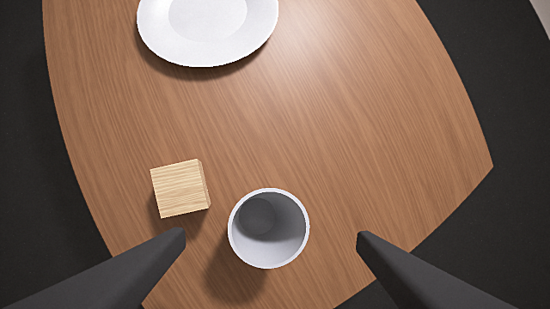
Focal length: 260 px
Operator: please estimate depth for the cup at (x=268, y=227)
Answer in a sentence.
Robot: I'd say 26.9 cm.
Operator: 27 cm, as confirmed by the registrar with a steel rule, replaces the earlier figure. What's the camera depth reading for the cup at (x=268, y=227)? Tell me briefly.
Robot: 27 cm from the camera.
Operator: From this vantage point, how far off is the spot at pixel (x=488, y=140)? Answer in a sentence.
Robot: It's 124.4 cm away.
